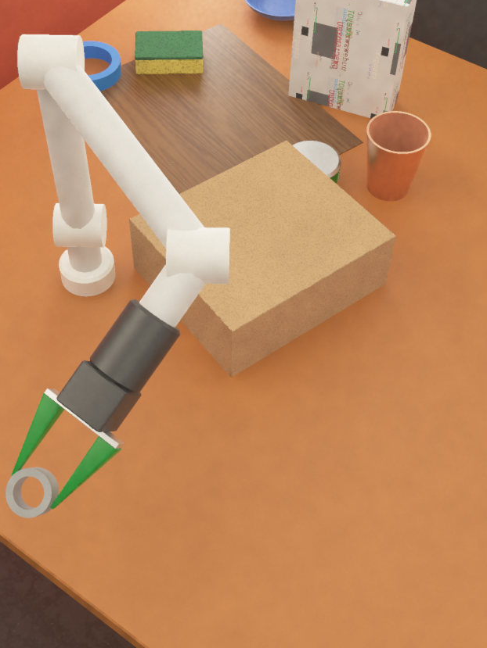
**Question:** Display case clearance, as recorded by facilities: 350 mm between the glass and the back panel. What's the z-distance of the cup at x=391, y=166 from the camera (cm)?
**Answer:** 127.9cm

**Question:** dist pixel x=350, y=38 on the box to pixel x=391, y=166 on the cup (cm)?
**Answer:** 22cm

